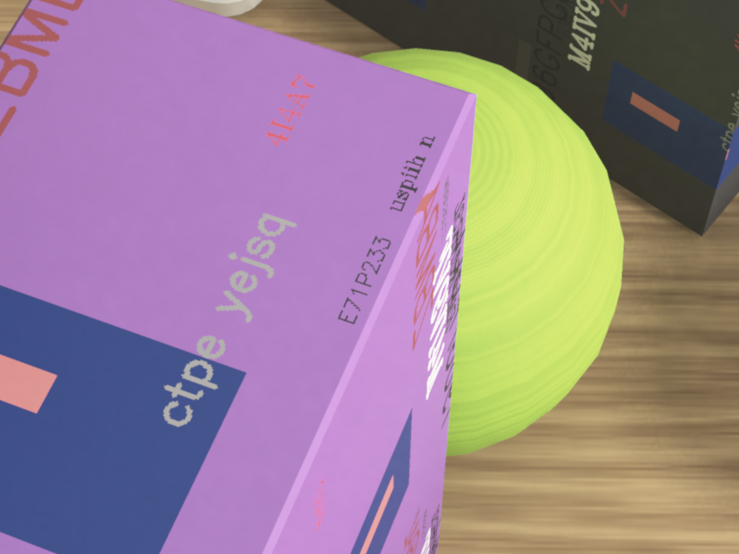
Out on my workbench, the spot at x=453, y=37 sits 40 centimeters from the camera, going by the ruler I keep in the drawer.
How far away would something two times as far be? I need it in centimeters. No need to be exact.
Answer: 80
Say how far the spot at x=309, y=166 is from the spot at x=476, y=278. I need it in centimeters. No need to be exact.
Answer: 10
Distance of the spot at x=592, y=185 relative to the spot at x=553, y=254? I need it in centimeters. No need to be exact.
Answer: 2
